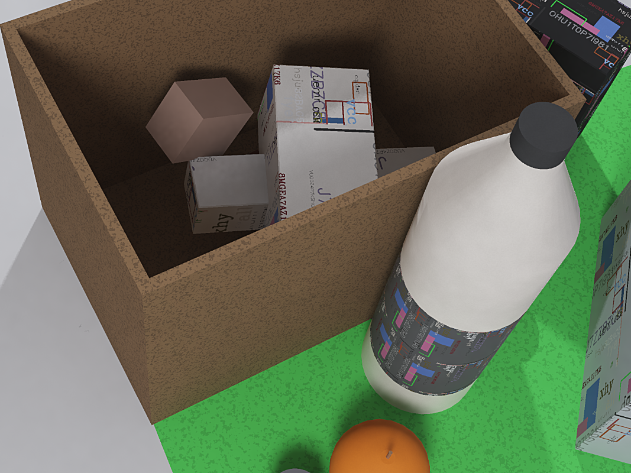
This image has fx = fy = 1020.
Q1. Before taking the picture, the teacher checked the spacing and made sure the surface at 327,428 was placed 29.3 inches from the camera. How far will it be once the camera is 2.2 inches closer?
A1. 27.1 inches

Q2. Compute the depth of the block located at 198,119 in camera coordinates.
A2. Approximately 27.2 inches

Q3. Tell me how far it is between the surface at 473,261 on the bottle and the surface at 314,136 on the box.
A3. Approximately 7.4 inches

